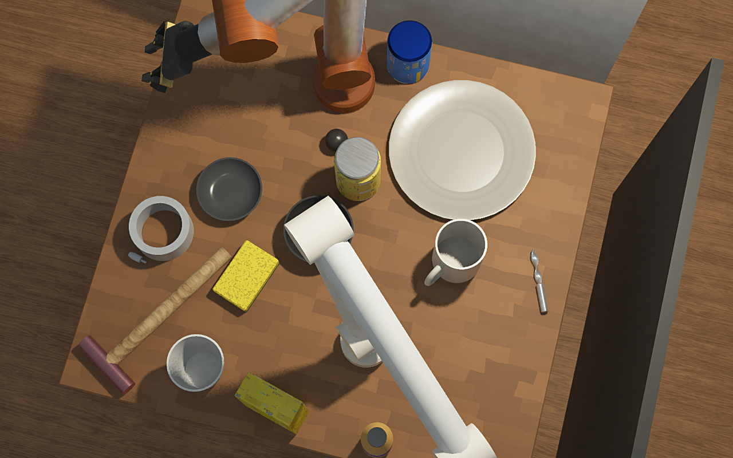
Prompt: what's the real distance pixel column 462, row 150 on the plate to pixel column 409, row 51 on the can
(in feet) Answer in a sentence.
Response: I'd say 0.6 ft.

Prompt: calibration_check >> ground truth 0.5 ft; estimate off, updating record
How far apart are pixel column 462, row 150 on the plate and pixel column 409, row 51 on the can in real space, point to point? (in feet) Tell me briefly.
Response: Straight line: 0.5 ft.

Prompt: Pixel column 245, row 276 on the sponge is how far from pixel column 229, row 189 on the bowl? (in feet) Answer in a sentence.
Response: It comes to 0.4 ft.

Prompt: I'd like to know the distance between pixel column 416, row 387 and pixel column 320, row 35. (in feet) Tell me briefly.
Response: Straight line: 1.6 ft.

